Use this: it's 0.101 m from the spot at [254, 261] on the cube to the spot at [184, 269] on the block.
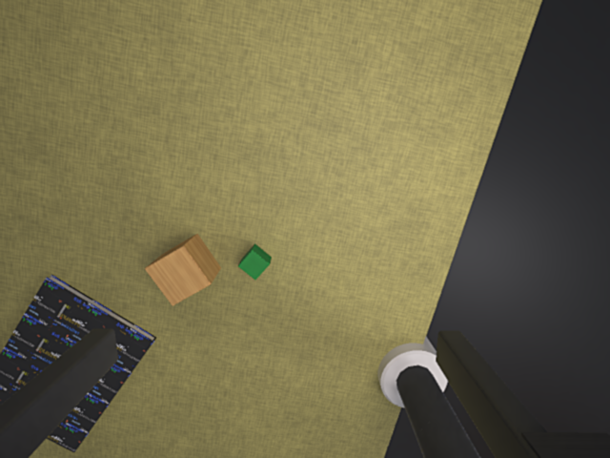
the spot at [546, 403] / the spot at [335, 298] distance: 1.948 m.
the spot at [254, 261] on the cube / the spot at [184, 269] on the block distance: 0.101 m.
